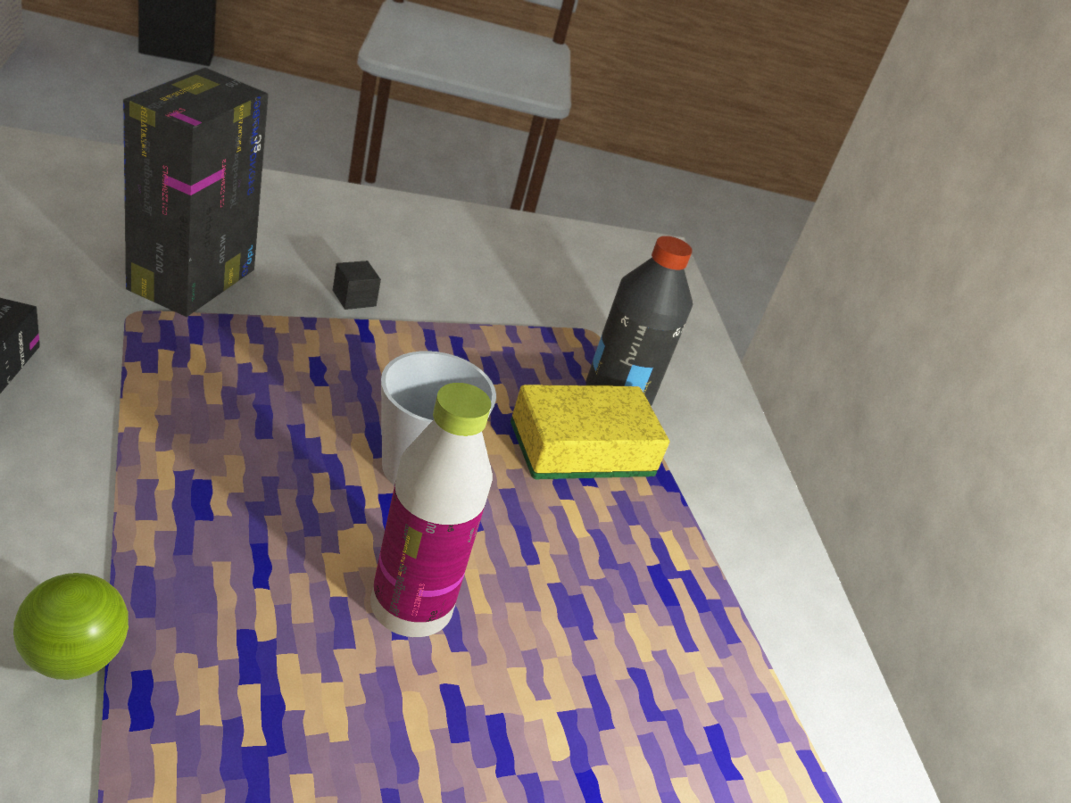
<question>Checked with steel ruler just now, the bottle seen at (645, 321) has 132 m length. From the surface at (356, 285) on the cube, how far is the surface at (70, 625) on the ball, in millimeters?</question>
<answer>Roughly 426mm</answer>
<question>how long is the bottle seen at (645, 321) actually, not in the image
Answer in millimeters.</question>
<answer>It looks closer to 132mm, so I'd double-check that 132 m.</answer>
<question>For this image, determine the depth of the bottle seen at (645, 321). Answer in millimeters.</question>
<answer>Roughly 799mm</answer>
